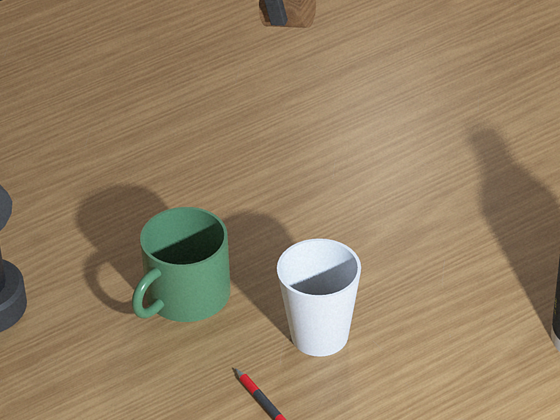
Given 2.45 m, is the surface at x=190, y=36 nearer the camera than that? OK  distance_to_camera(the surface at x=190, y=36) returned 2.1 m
yes
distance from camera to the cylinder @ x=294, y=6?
1.8 m
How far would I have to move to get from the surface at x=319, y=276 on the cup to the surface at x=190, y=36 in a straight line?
0.46 m
